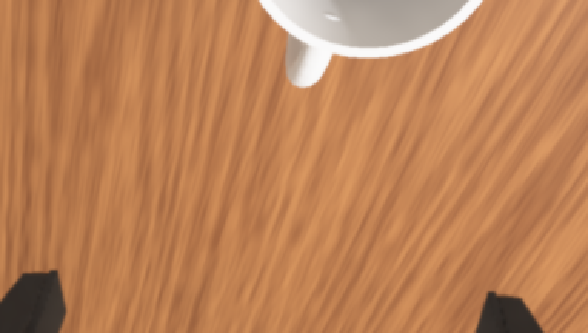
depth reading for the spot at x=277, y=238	0.407 m
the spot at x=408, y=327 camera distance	0.457 m
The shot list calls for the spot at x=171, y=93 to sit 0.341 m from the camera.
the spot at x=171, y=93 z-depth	0.342 m
